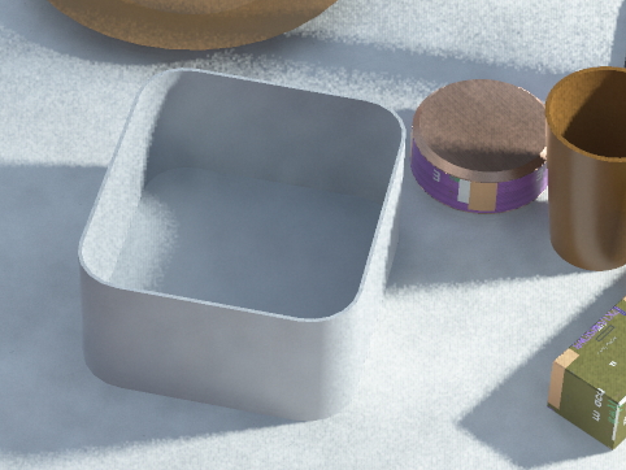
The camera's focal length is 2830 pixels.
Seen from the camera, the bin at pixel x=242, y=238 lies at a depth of 5.3 ft.
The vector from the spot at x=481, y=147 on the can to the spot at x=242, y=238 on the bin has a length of 0.5 ft.
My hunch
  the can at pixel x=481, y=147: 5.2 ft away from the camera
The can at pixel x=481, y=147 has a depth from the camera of 5.4 ft.
